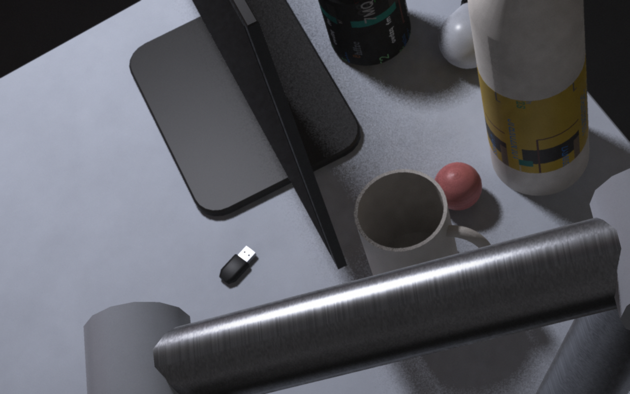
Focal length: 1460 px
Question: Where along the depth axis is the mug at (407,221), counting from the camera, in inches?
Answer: 50.4

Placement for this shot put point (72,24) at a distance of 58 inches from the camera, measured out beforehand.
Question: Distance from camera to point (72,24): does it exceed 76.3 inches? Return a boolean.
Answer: False

